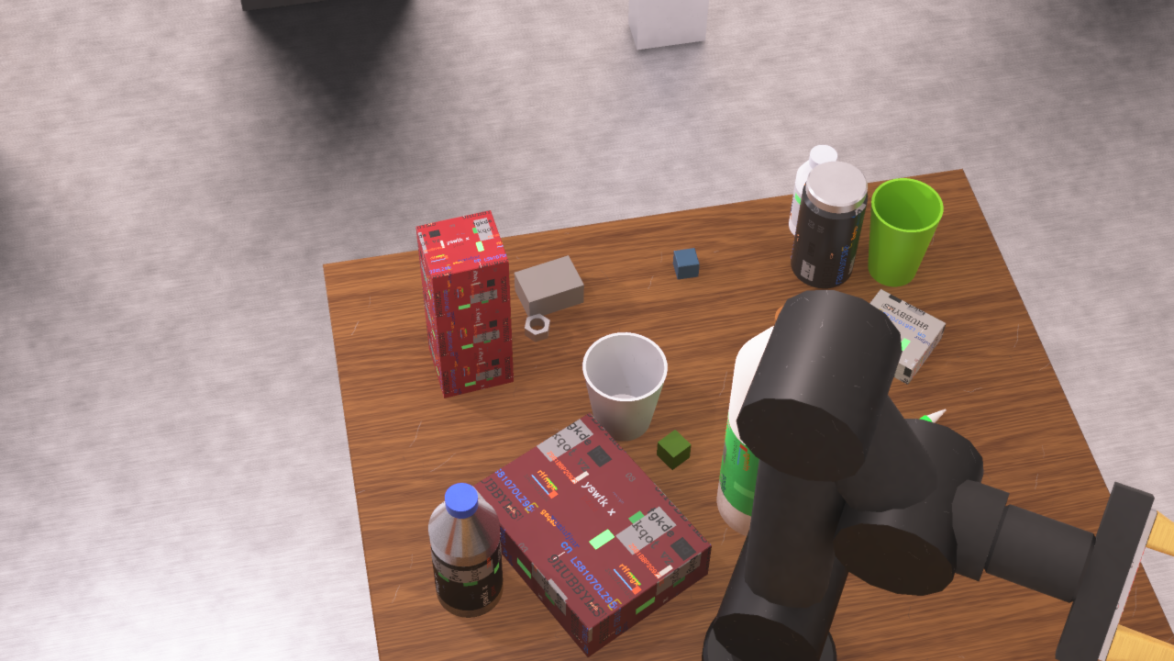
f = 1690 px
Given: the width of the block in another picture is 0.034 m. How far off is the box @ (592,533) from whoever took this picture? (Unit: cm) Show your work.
Actual span ≈ 20.4 cm
Edges: (525, 452), (656, 610)
Span in the image = √((656 - 525)² + (610 - 452)²) = 205 px
Distance = focal length · actual span / span in the image = 1690 · 20.4 / 205 = 168.2 cm
